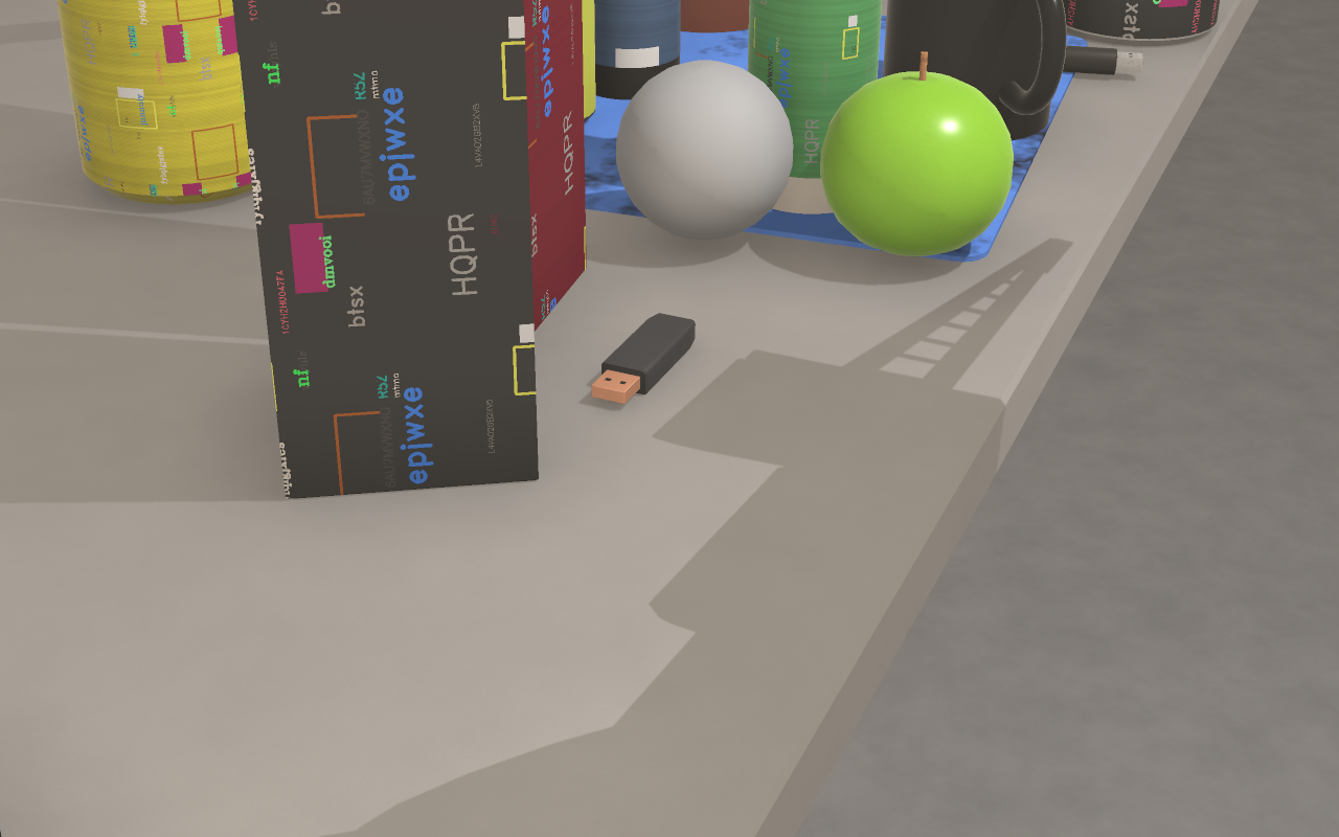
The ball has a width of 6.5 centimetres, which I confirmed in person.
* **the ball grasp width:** 6.5 centimetres
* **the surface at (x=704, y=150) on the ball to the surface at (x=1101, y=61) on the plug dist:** 28.8 centimetres
